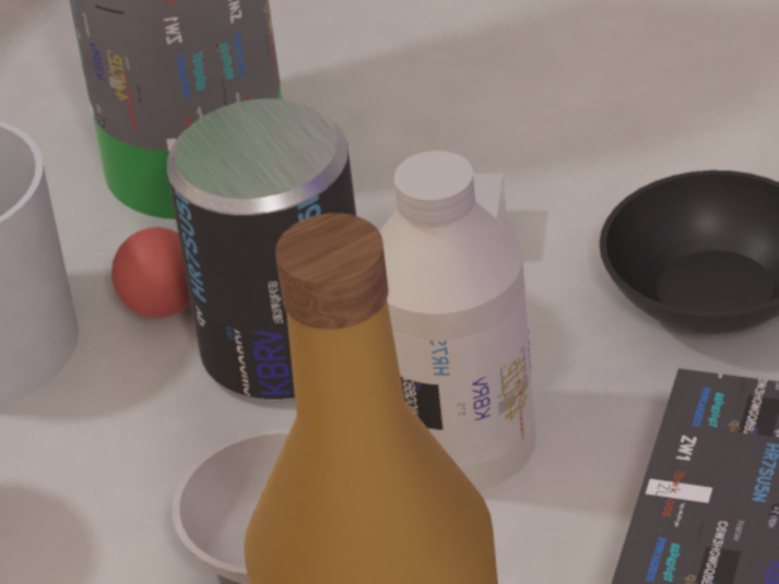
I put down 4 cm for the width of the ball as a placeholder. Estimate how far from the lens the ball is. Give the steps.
True span ~ 3.2 cm
Endpoints: (113, 280), (184, 267)
Span in the image = sqrt((184 - 113)**2 + (280 - 267)**2) = 72 px
Focal length ~ 2750 px
Depth = focal length * true span / span in the image = 2750 * 3.2 / 72 = 122.2 cm
